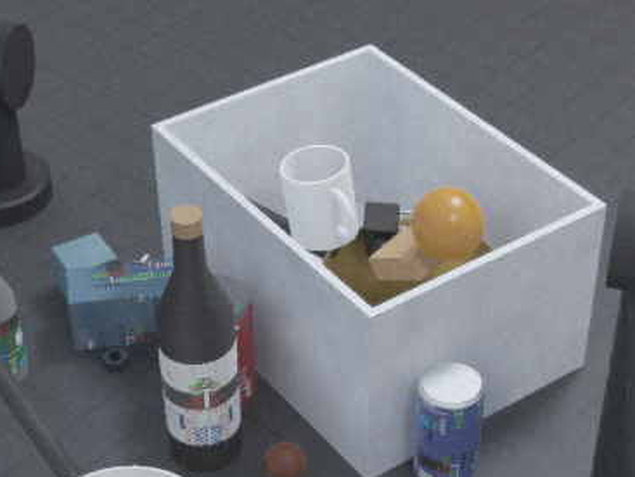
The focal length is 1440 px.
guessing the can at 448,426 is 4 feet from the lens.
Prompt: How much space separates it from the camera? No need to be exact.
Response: roughly 5 feet

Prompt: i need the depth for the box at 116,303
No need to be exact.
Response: roughly 5 feet

